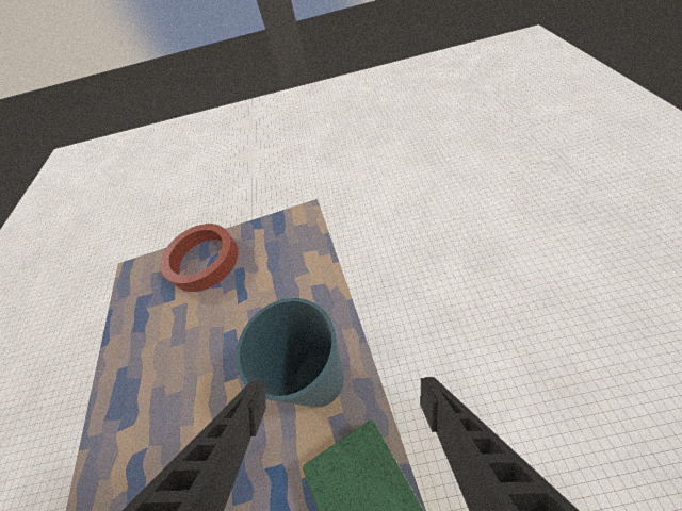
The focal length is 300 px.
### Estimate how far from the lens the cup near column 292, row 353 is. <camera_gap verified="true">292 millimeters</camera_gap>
292 millimeters

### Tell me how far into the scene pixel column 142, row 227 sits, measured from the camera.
487 millimeters

